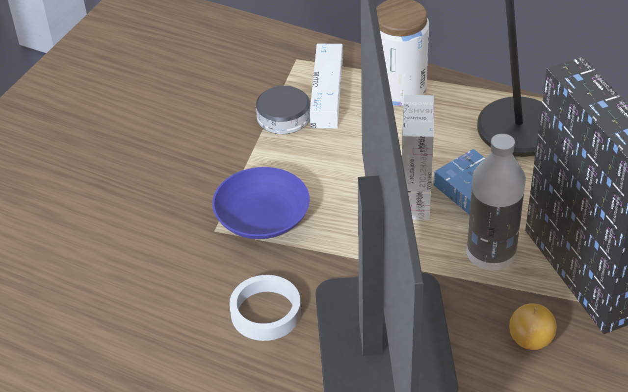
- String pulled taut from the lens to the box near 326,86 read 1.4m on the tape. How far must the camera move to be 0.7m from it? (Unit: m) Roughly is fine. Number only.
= 0.7
